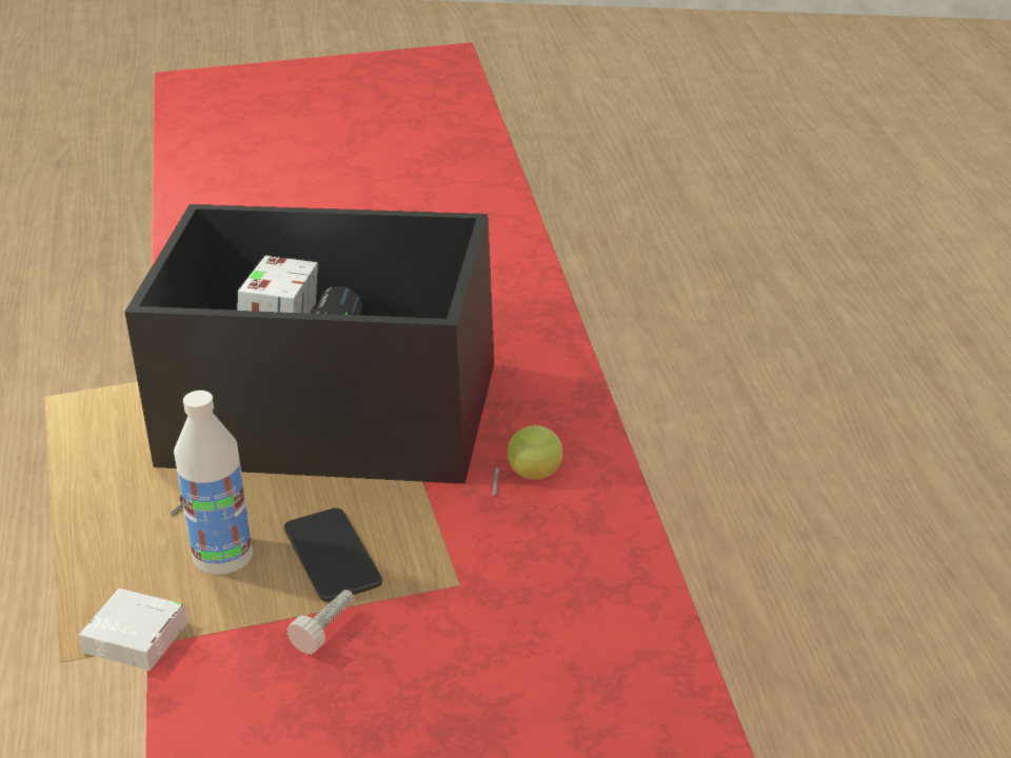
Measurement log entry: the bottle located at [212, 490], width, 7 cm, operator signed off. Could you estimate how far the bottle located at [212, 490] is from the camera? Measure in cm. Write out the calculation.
Actual span ≈ 7.0 cm (given)
Edges: (180, 487), (241, 477)
Apparent span = sqrt((241 - 180)^2 + (487 - 477)^2) = 62 px
Focal length ≈ 1690 px
Depth = focal length * actual span / apparent span = 1690 * 7.0 / 62 = 190.8 cm
